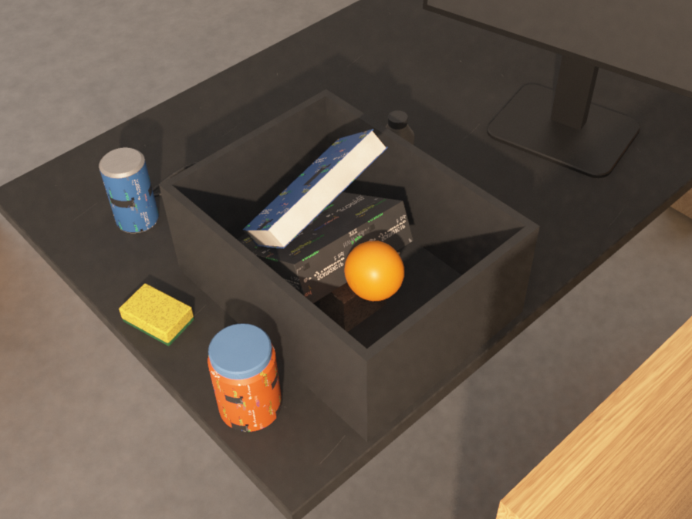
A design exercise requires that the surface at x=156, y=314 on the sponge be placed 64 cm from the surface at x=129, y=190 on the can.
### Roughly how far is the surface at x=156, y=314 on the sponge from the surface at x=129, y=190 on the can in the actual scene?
20.1 cm.

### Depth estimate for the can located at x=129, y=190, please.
126.2 cm.

